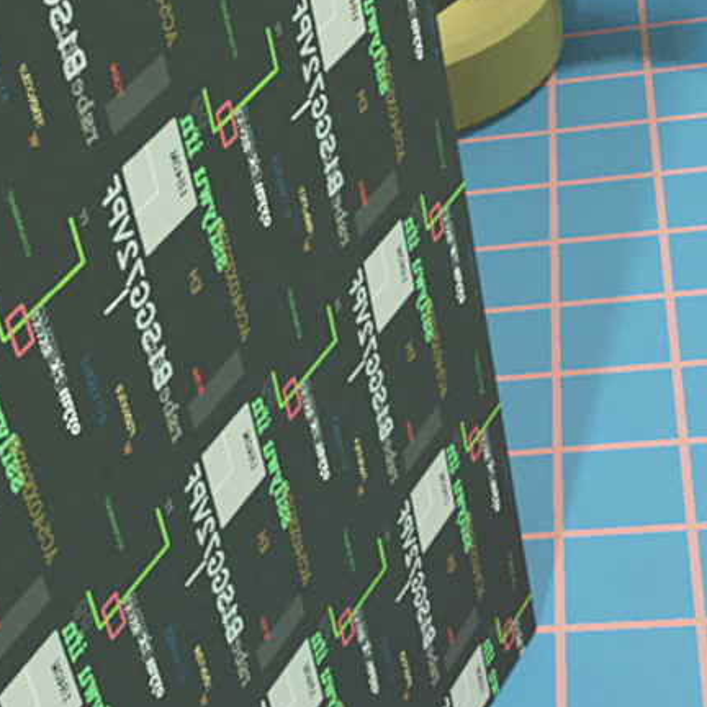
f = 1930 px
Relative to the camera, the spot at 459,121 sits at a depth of 70cm.
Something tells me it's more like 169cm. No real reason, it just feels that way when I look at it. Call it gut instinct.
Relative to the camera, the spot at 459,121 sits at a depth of 70cm.
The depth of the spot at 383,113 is 38cm.
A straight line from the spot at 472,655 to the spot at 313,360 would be 12cm long.
